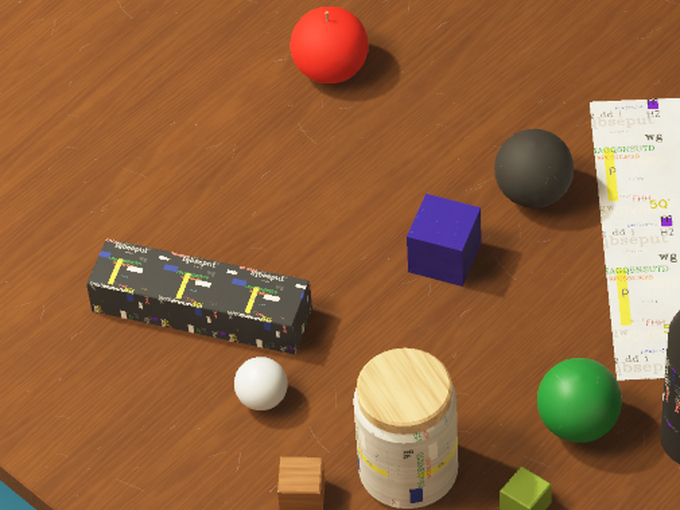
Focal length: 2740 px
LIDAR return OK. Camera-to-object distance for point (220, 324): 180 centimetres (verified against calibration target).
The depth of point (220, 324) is 180 centimetres.
